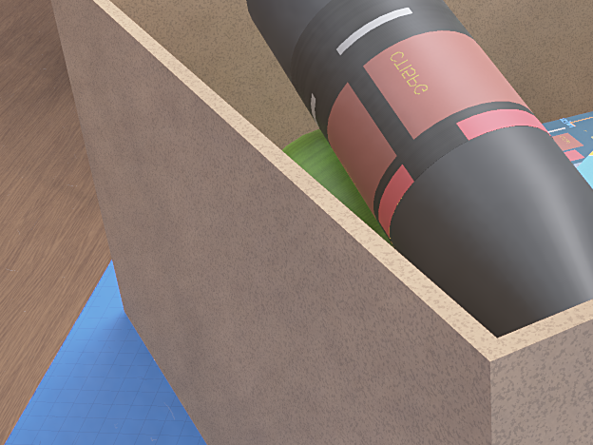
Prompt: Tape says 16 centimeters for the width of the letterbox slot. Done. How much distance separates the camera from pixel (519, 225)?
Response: 29.6 centimeters

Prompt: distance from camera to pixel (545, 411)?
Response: 18 centimeters

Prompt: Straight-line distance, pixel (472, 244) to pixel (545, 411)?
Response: 12.2 centimeters

